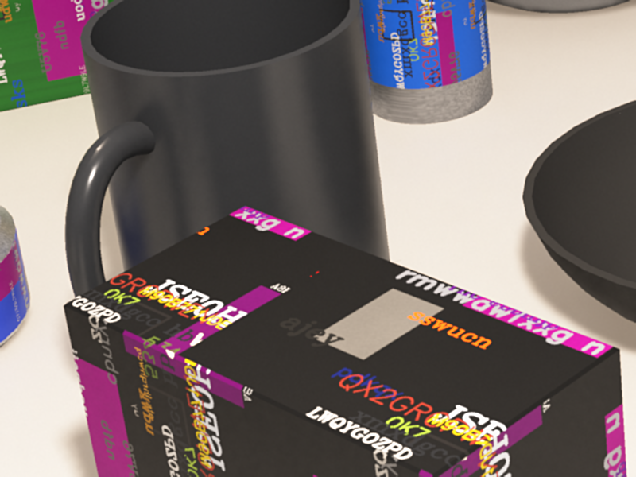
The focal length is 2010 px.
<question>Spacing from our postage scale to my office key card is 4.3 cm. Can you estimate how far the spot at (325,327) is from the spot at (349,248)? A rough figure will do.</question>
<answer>around 4 cm</answer>
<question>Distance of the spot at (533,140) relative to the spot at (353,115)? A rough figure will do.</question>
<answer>around 17 cm</answer>
